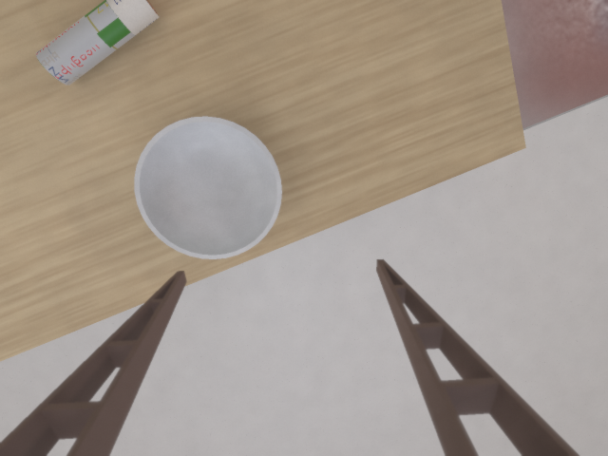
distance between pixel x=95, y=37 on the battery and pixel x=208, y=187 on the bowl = 10.5 cm
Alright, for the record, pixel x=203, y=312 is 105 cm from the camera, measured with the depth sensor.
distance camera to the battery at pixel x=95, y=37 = 18.5 cm
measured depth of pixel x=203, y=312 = 105 cm
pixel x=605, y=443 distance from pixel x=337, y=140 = 203 cm
